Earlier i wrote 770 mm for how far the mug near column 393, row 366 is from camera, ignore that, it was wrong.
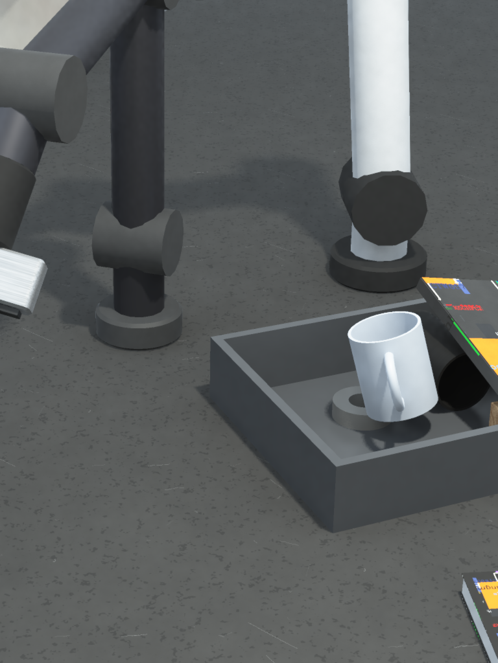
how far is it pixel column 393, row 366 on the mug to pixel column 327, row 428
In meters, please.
0.13 metres
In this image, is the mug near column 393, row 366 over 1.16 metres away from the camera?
yes
